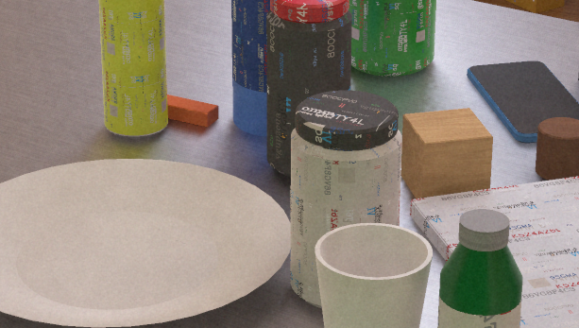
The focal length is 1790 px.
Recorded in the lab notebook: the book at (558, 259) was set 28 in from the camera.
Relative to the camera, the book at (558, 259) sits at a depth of 28 in.
